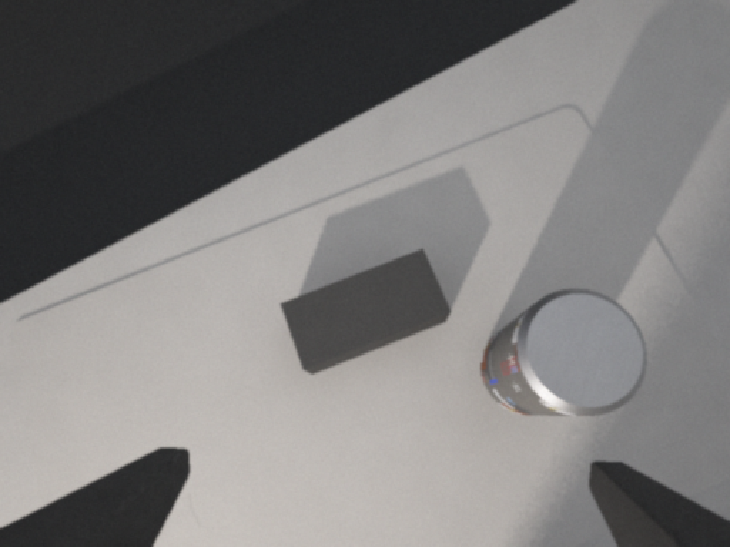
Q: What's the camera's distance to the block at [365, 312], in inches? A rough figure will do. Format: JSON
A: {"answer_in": 14}
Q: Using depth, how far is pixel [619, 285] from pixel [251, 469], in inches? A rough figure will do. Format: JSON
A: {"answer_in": 12}
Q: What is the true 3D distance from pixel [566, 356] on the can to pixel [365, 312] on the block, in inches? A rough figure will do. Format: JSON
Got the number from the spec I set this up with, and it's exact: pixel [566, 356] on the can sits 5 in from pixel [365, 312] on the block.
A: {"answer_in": 5}
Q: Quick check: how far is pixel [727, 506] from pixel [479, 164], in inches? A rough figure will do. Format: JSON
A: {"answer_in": 11}
